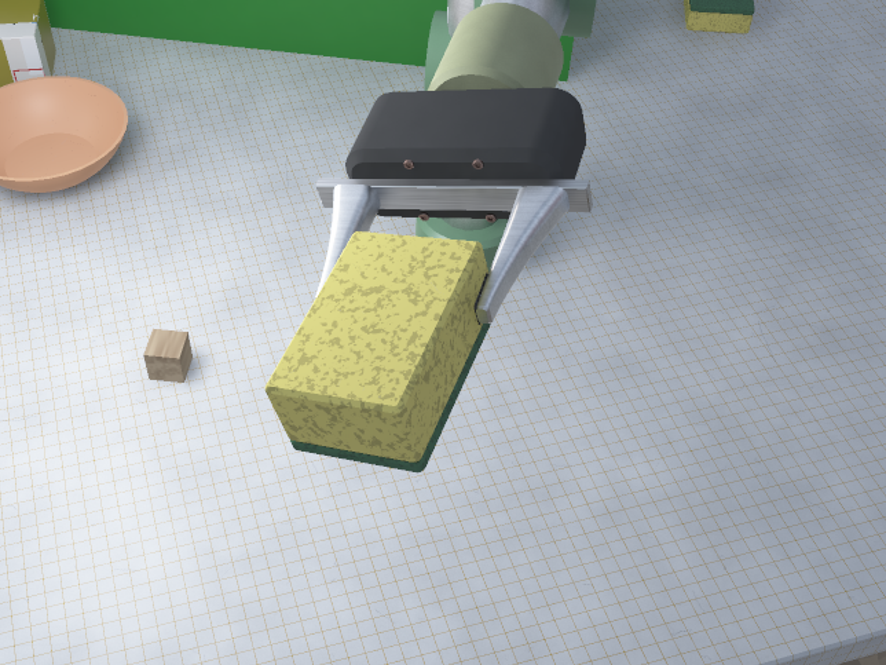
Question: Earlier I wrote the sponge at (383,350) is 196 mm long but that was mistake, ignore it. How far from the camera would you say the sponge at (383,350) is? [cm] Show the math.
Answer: True span: about 10.2 cm
Endpoints: (332, 456), (431, 238)
Span in pixels = sqrt((431 - 332)^2 + (456 - 238)^2) = 239 px
Focal length: about 1140 px
Depth = focal length * true span / span in pixels = 1140 * 10.2 / 239 = 48.7 cm
